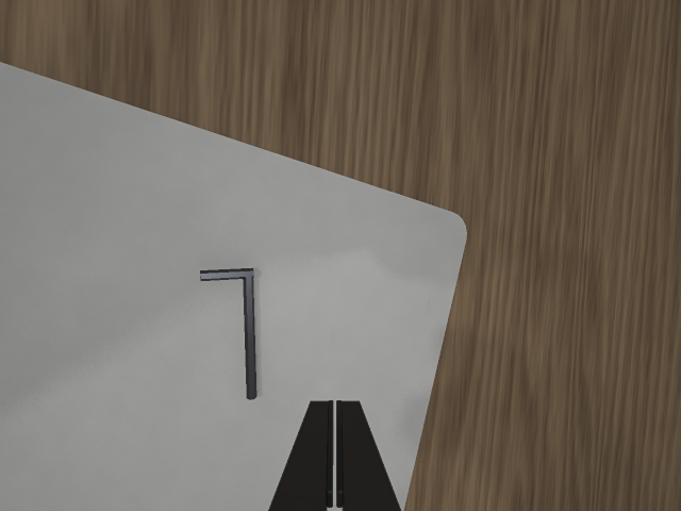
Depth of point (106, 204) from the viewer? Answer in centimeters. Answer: 18 centimeters
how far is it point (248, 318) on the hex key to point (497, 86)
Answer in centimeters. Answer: 21.8 centimeters
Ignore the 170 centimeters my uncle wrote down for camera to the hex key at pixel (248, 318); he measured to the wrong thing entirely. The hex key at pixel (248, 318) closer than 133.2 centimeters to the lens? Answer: yes
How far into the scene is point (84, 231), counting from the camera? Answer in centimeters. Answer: 17.7 centimeters
